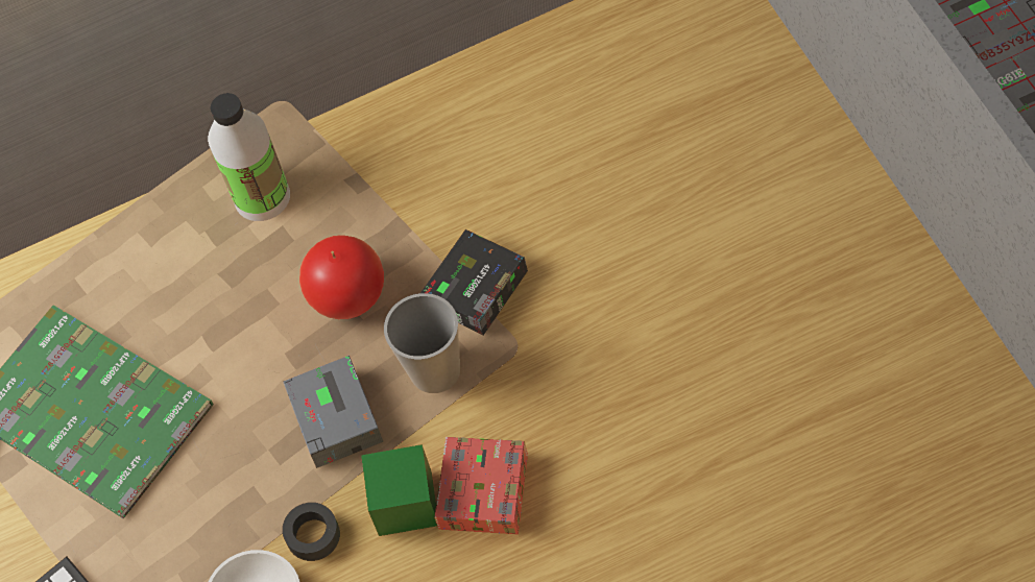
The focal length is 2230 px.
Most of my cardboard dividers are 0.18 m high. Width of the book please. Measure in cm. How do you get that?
Depth: about 219.7 cm
Edges: (48, 469), (126, 349)
Apparent size = sqrt((126 - 48)^2 + (469 - 349)^2) = 143 px
Physical size = depth * apparent size / focal length = 219.7 * 143 / 2230 = 14.1 cm
